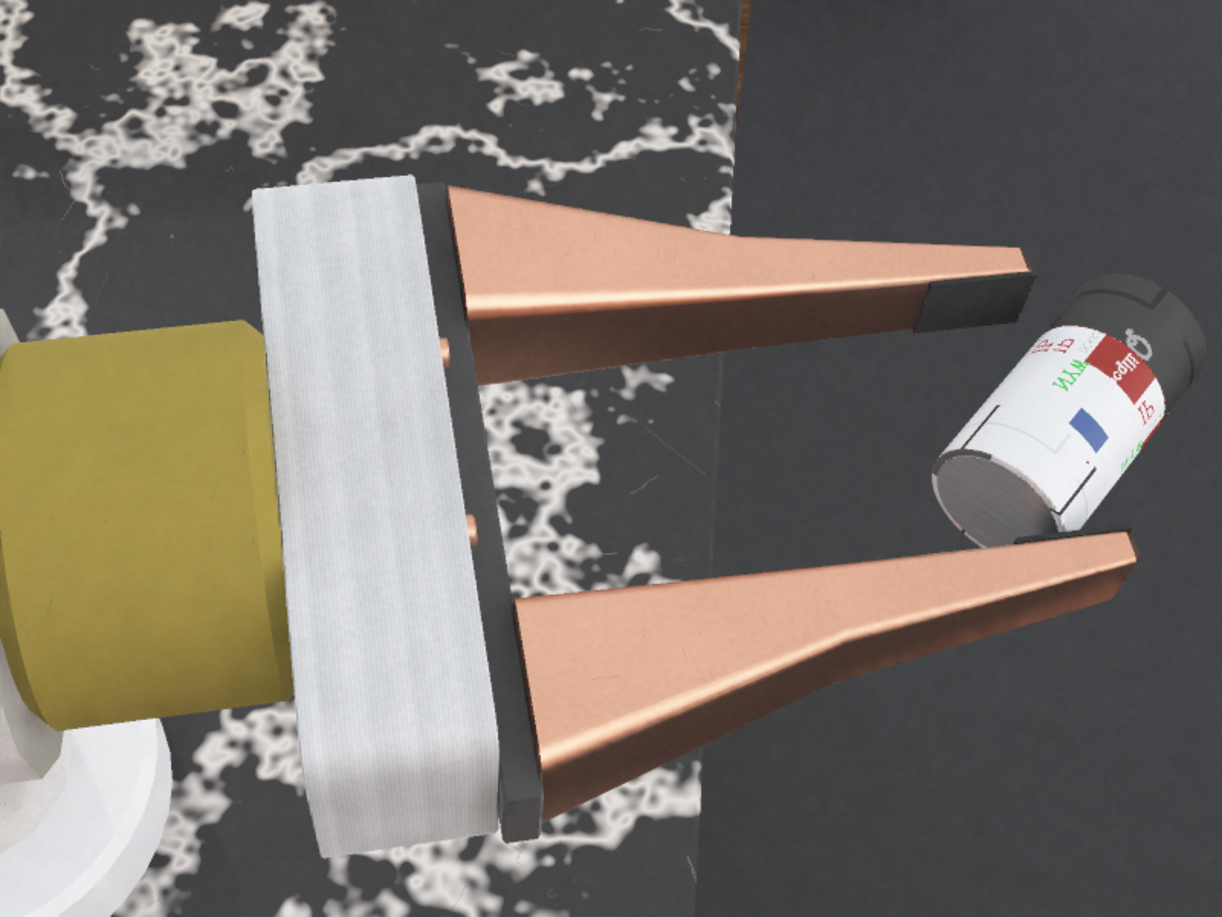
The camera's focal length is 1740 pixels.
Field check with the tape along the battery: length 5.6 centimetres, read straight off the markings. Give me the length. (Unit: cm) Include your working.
True size = 5.6 cm (your figure)
So the length is 5.6 cm.
